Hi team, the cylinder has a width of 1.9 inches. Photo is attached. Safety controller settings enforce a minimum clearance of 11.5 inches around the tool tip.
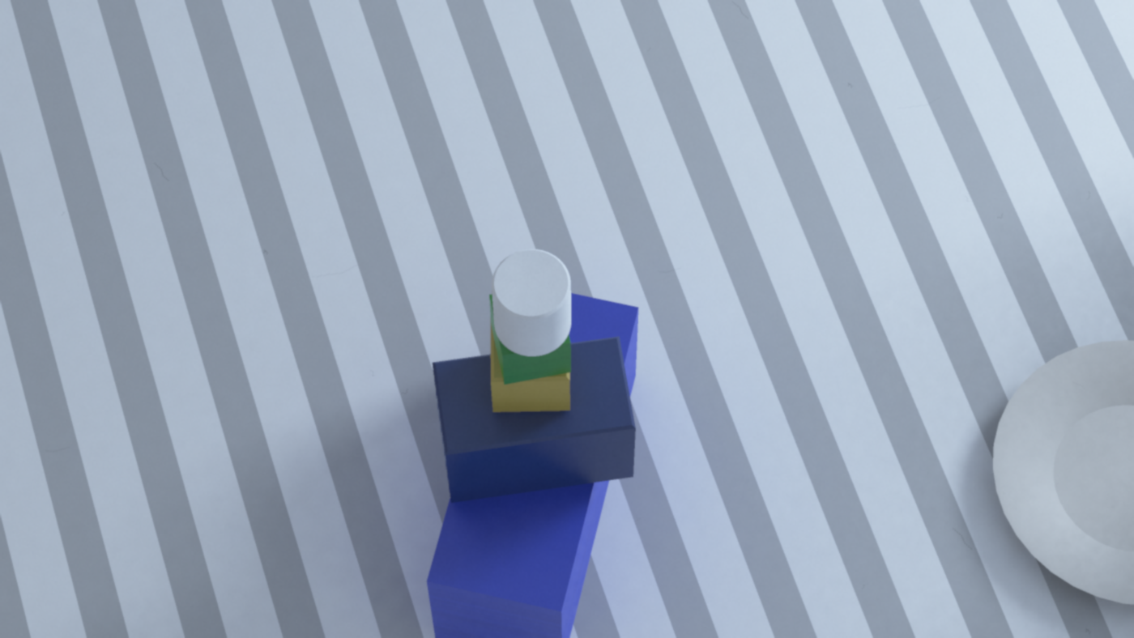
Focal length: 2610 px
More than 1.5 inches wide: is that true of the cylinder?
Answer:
Yep.
